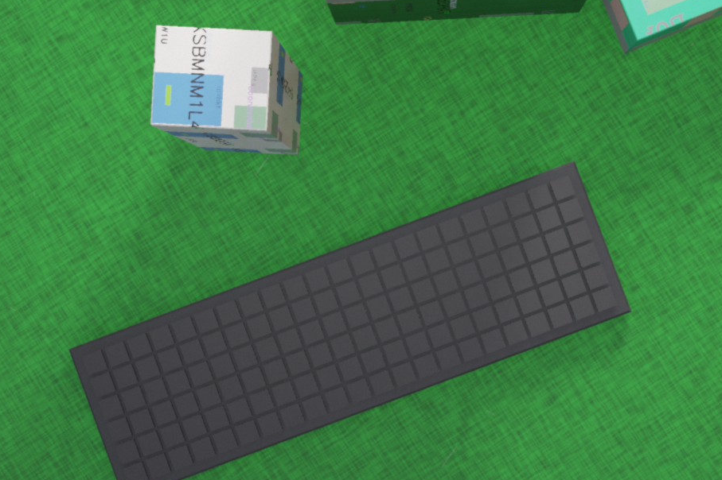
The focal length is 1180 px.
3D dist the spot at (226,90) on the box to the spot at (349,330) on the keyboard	256 millimeters
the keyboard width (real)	129 millimeters
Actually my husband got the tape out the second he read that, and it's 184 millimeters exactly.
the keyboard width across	184 millimeters
